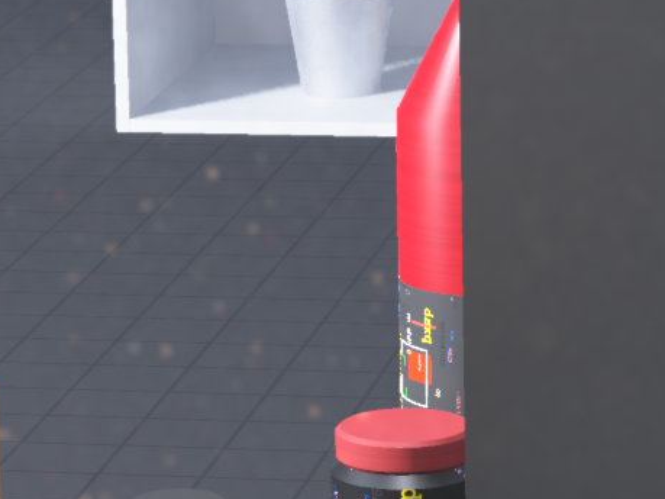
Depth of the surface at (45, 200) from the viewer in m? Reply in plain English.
The distance between the lens and the surface at (45, 200) is 2.99 metres.
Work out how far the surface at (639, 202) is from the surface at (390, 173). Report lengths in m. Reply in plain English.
In the real scene, the surface at (639, 202) and the surface at (390, 173) are separated by 1.37 metres, point to point.
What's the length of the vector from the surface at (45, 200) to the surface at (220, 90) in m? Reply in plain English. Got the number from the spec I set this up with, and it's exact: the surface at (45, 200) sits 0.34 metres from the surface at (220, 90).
The 3D distance between the surface at (45, 200) and the surface at (220, 90) comes to 0.34 metres.
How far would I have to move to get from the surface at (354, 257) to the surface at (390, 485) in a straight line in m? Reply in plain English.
Straight-line distance, the surface at (354, 257) to the surface at (390, 485): 0.85 metres.
